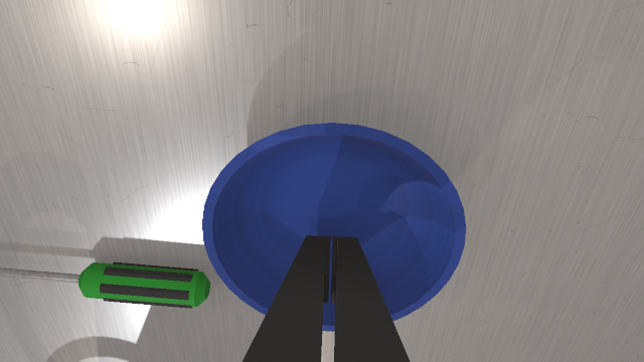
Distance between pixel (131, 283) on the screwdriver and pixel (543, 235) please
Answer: 15 cm
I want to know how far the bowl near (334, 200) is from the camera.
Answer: 13.5 cm
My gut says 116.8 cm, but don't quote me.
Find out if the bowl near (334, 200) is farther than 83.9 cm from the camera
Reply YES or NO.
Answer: NO
